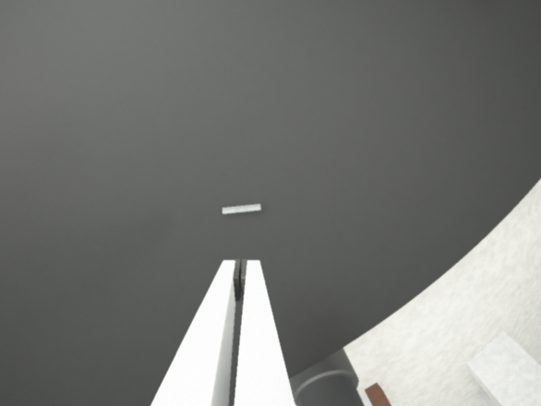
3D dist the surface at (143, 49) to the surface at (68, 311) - 27.5cm
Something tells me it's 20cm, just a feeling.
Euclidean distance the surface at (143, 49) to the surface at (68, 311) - 27.5cm
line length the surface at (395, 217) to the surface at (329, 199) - 7.8cm
